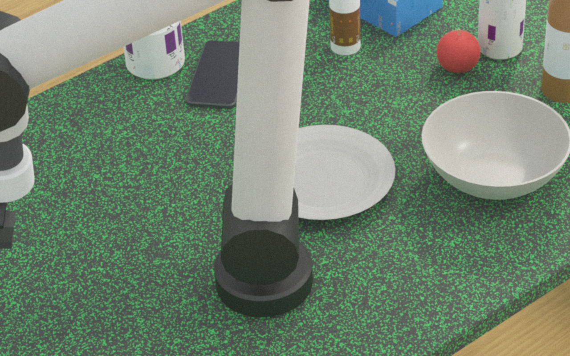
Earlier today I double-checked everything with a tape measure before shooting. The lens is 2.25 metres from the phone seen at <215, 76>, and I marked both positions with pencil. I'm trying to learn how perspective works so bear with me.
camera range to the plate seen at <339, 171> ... 2.08 metres
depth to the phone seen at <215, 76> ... 2.25 metres
